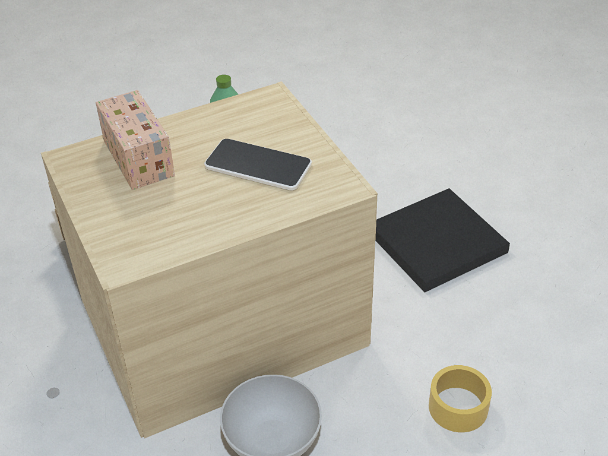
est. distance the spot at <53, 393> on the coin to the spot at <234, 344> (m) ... 0.3
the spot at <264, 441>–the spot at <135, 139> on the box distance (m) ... 0.5
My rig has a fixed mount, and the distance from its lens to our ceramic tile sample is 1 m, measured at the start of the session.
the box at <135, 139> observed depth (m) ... 1.3
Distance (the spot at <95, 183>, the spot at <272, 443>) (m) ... 0.5
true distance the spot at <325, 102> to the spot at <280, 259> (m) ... 0.8
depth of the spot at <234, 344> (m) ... 1.4
